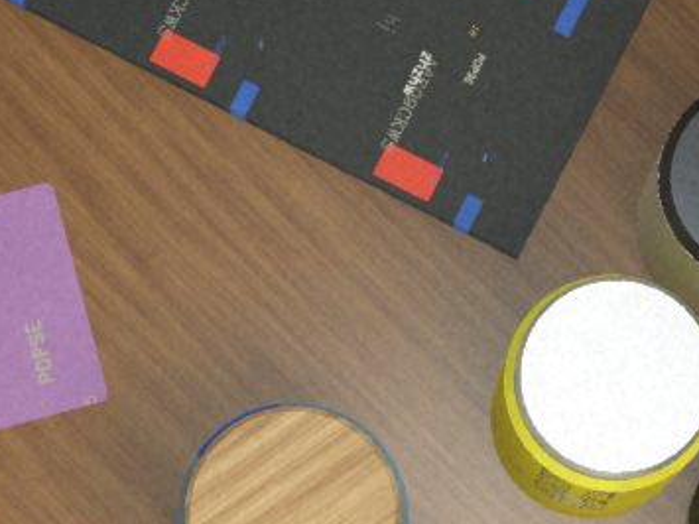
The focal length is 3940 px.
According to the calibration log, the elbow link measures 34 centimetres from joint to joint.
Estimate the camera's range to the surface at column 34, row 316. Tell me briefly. The surface at column 34, row 316 is at a depth of 148 centimetres.
